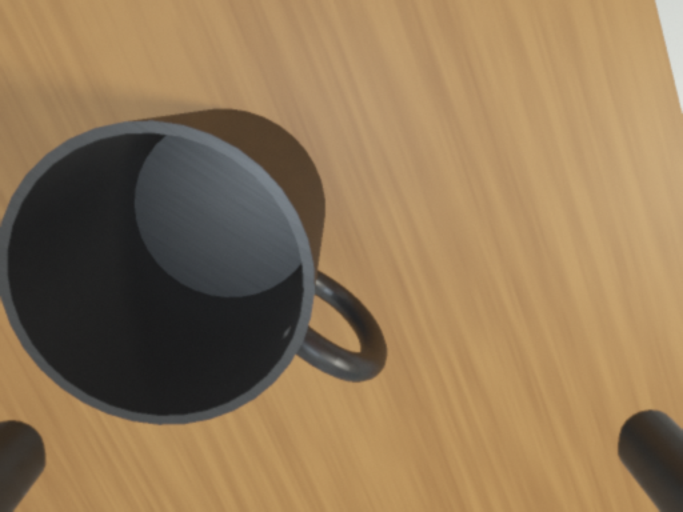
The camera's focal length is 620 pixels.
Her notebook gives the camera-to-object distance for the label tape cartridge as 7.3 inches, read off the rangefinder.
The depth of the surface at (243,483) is 12.5 inches.
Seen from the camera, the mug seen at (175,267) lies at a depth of 11.1 inches.
